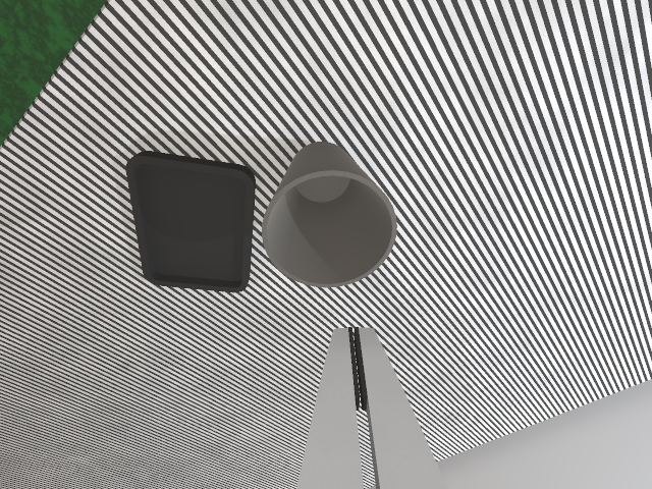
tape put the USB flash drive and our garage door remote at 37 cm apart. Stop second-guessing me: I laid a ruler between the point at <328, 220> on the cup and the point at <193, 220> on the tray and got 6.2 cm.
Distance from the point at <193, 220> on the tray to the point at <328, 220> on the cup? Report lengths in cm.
6.2 cm
